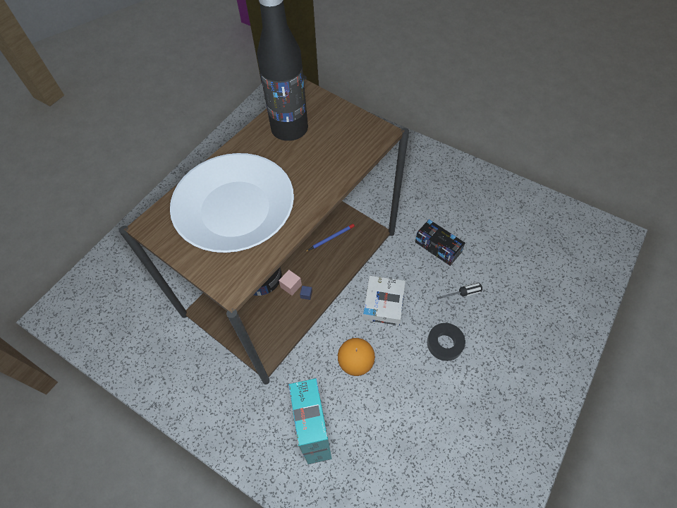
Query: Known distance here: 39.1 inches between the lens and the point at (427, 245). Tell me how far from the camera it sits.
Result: 39.1 inches.
